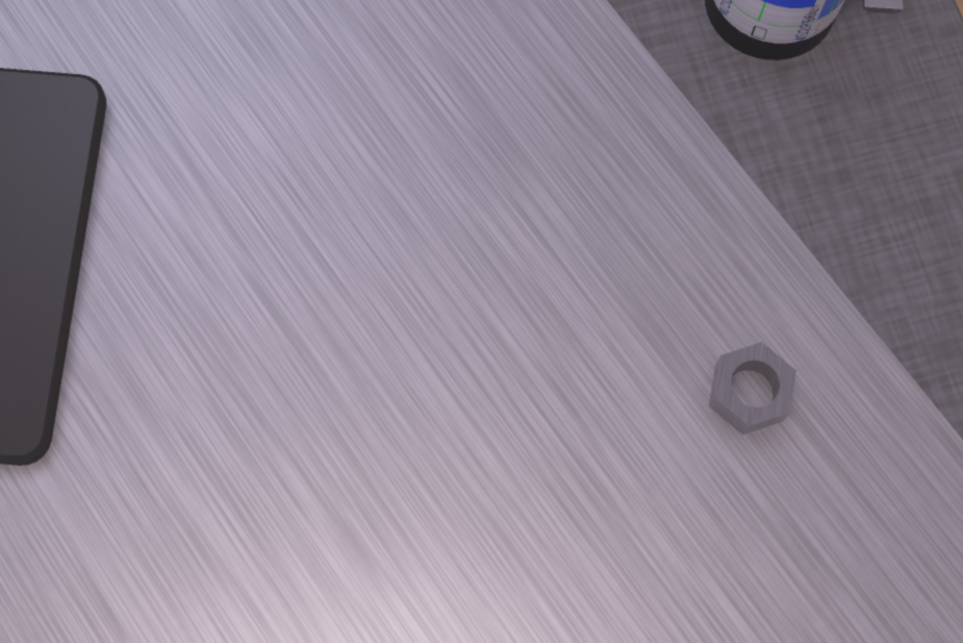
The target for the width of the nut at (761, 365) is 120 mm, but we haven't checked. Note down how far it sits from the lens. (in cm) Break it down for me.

Actual size ≈ 2.9 cm
Opposite edges: (718, 360), (786, 416)
Apparent size = sqrt((786 - 718)^2 + (416 - 360)^2) = 88 px
Focal length ≈ 1820 px
Distance from the camera = focal length * actual size / apparent size = 1820 * 2.9 / 88 = 60.0 cm
